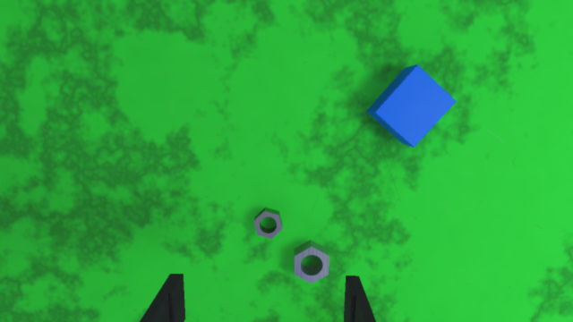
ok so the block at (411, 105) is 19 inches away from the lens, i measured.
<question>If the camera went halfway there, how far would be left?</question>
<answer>9.5 inches.</answer>
